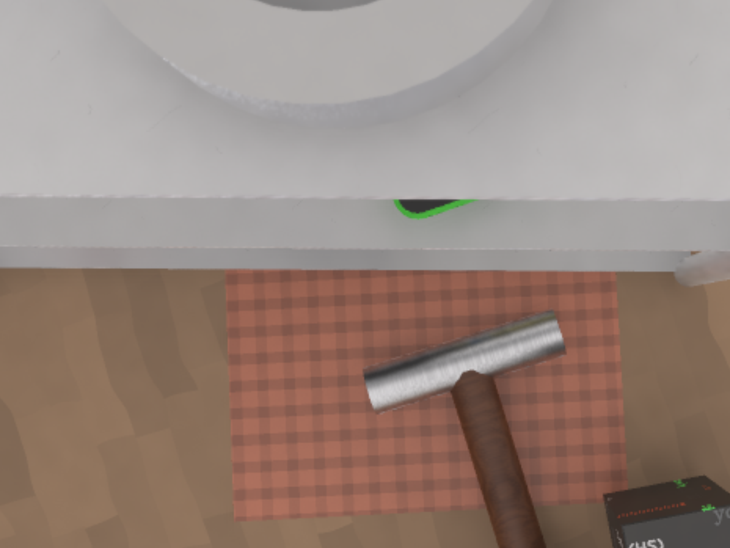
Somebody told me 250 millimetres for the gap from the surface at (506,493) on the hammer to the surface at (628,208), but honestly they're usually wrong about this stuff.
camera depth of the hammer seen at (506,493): 986 millimetres
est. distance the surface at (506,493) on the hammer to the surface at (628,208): 313 millimetres
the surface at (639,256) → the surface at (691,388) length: 80 millimetres
